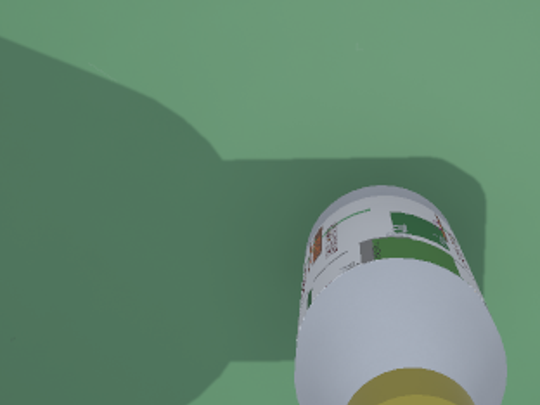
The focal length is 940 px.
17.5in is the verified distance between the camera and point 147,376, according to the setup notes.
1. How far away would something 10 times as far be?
175in
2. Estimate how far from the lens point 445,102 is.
15.9in
